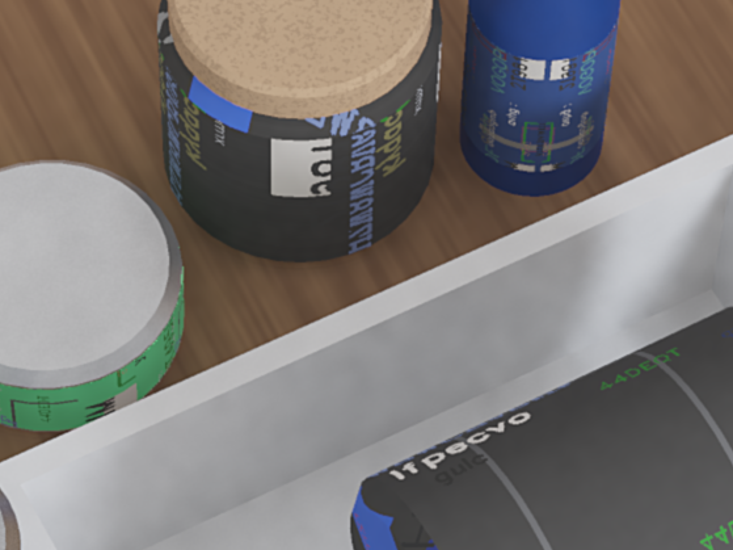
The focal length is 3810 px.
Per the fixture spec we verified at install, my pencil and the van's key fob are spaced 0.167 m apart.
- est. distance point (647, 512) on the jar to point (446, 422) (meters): 0.177
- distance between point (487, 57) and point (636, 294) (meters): 0.089
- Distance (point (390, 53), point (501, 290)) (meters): 0.08
